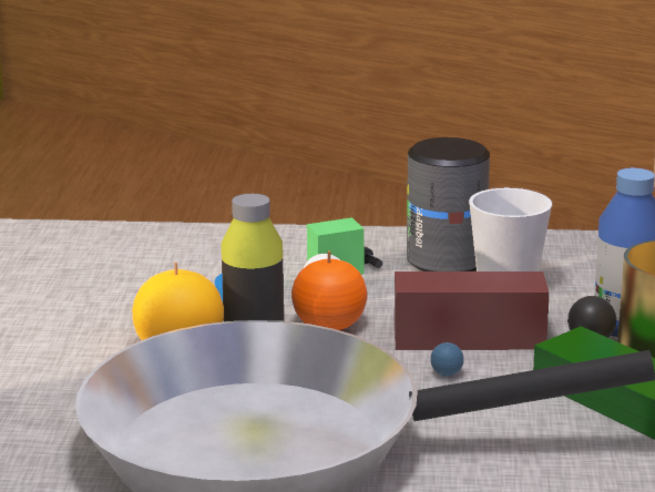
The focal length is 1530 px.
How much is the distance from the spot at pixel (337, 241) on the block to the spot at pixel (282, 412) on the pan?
roughly 10.4 inches
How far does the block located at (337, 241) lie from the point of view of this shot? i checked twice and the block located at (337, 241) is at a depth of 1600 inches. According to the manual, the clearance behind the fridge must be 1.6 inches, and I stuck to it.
It looks closer to 53.9 inches, so I'd double-check that 1600 inches.
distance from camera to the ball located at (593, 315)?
roughly 48.5 inches
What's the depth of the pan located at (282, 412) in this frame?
roughly 45 inches
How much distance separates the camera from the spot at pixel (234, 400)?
roughly 45.7 inches
